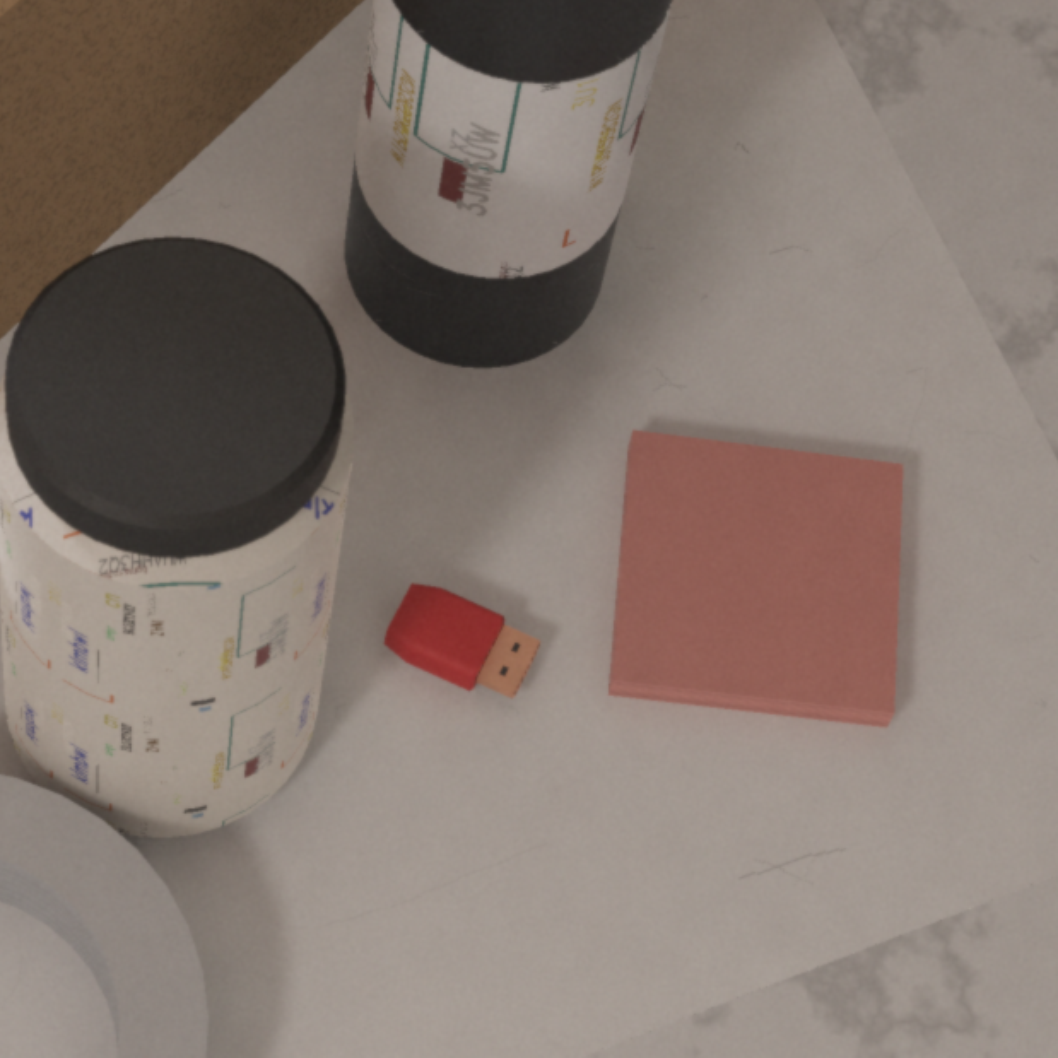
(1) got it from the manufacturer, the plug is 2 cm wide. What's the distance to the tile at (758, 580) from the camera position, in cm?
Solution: 86.7
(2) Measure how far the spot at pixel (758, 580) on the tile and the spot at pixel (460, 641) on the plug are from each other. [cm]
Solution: 7.7
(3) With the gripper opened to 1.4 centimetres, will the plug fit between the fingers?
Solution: No
